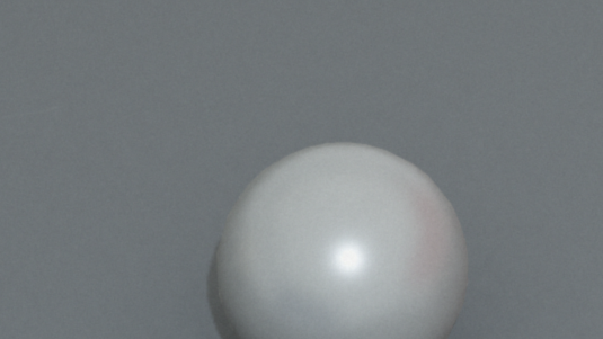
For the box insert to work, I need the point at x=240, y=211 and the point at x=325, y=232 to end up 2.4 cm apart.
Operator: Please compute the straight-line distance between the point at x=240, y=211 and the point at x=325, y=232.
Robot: about 2.5 cm
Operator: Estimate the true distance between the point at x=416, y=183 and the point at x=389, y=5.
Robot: about 13 cm
